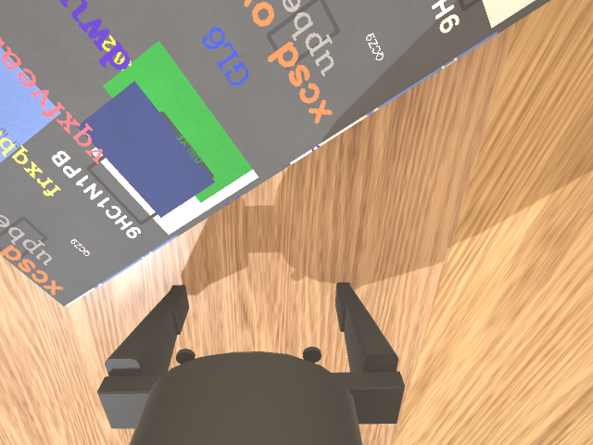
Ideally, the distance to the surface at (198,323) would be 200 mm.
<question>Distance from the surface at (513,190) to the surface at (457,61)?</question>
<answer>Between the surface at (457,61) and the surface at (513,190), the distance is 56 mm.</answer>
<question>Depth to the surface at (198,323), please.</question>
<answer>The depth of the surface at (198,323) is 164 mm.</answer>
